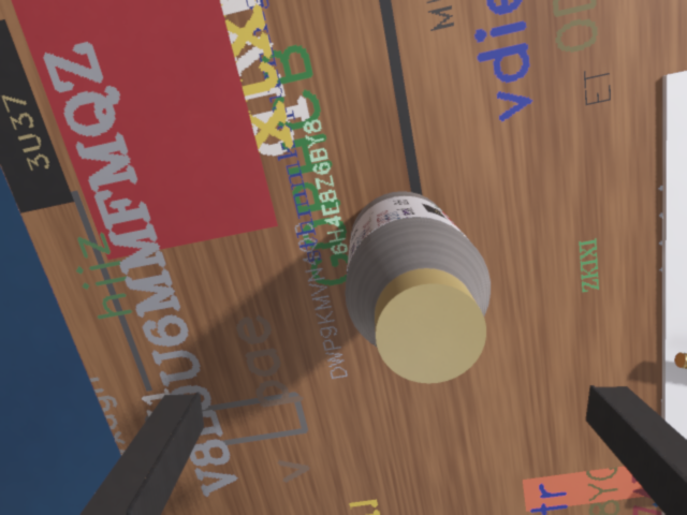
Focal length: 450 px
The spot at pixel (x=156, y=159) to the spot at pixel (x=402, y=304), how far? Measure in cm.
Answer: 15.2 centimeters
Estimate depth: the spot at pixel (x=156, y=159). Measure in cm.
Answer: 21.2 centimeters
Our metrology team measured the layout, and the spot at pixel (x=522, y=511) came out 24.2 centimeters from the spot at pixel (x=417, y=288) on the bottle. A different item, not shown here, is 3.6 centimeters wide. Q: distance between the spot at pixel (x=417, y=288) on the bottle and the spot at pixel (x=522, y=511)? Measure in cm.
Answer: 24.2 centimeters
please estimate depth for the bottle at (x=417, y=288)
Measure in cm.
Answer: 12.9 centimeters
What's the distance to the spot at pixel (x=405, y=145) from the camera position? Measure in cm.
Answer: 22.6 centimeters
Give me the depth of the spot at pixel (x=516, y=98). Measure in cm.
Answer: 21.7 centimeters
